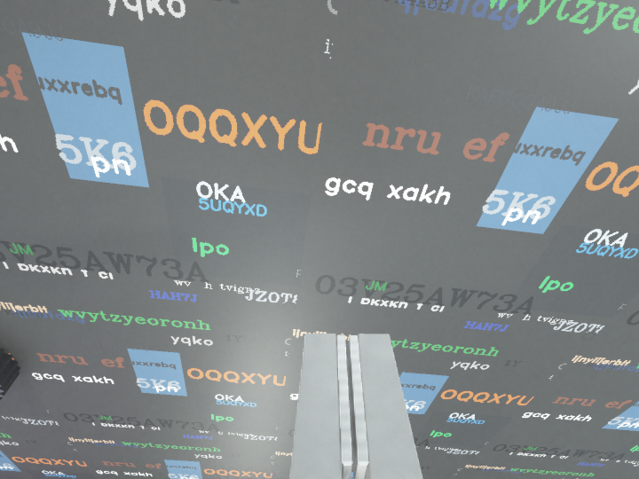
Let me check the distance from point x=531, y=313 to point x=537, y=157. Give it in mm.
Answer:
As the crow flies, point x=531, y=313 to point x=537, y=157 is 85 mm.
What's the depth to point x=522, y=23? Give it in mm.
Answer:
In camera coordinates, point x=522, y=23 has a depth of 99 mm.
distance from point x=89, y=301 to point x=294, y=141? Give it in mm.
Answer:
The Euclidean distance from point x=89, y=301 to point x=294, y=141 measures 128 mm.
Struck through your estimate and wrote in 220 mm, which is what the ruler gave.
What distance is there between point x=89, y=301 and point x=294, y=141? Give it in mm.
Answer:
Going straight from point x=89, y=301 to point x=294, y=141 covers 220 mm.
